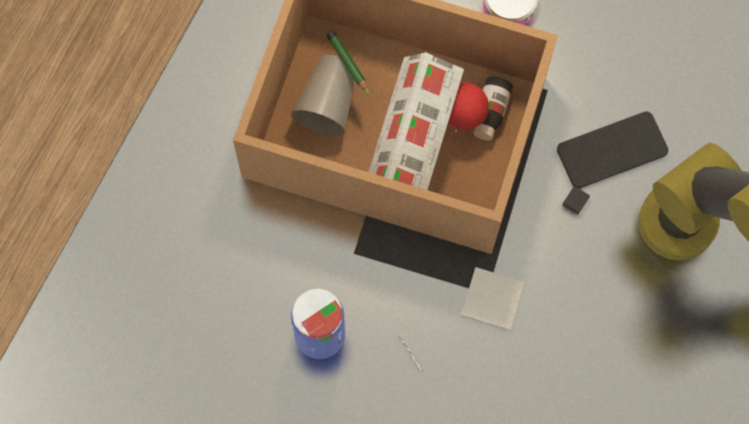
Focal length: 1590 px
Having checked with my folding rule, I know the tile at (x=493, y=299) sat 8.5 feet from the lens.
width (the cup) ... 0.3 feet
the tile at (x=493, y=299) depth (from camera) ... 8.5 feet
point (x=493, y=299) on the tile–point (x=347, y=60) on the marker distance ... 1.5 feet
